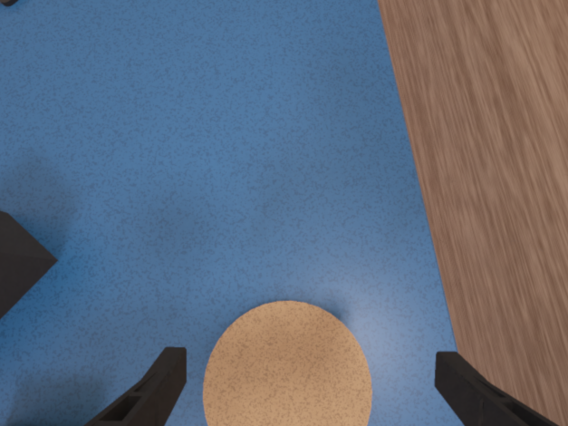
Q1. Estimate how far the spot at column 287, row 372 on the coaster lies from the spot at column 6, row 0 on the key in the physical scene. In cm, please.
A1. 32.9 cm

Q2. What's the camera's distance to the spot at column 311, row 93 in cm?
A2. 23.2 cm

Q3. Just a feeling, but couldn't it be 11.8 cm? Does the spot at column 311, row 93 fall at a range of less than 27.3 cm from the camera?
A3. yes

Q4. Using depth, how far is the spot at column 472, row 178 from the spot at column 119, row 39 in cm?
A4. 42.8 cm

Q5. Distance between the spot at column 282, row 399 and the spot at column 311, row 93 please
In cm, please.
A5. 19.6 cm

